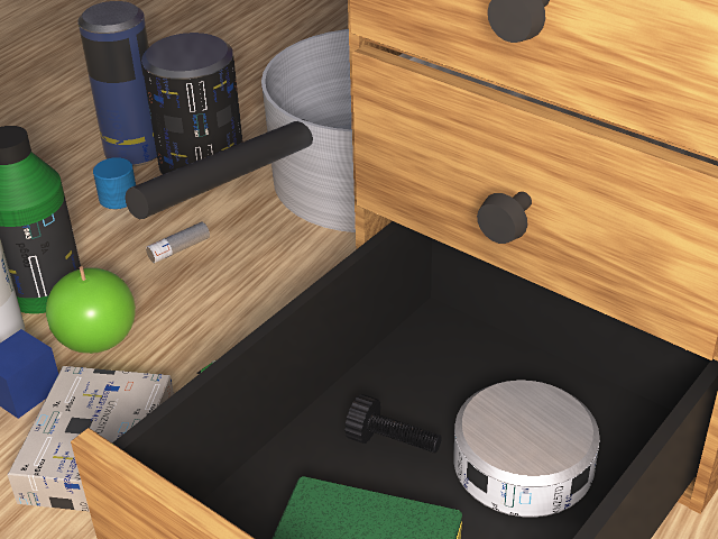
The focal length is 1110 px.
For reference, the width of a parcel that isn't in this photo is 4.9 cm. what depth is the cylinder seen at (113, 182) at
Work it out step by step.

Physical span ≈ 3.1 cm
Edges: (97, 186), (135, 179)
Apparent span = √((135 − 97)² + (186 − 179)²) = 39 px
Depth = focal length × physical span ÷ apparent span = 1110 × 3.1 ÷ 39 = 88.2 cm
